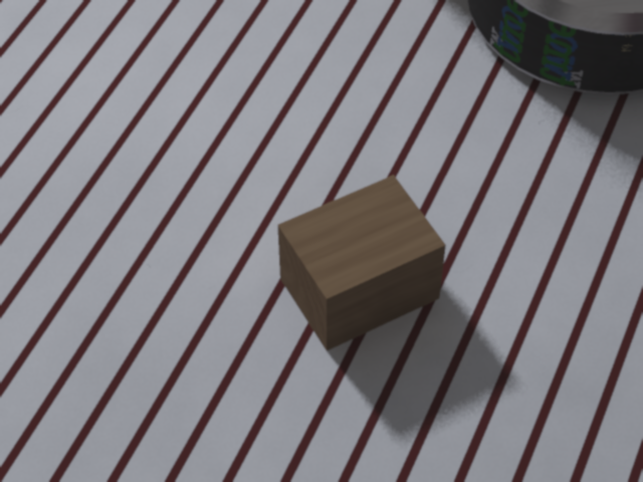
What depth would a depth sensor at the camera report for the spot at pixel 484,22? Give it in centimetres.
43.2 cm

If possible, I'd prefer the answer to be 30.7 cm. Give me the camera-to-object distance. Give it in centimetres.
43.2 cm

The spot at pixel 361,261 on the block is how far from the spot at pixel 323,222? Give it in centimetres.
1.7 cm

